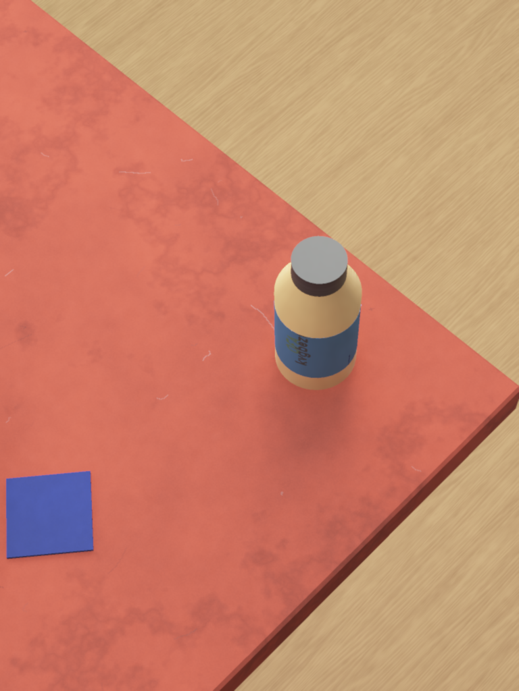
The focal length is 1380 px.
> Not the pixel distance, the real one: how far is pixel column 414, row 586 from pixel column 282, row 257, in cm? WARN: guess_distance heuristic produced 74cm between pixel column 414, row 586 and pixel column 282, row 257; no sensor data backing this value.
80.9
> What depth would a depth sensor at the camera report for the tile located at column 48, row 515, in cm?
76.6
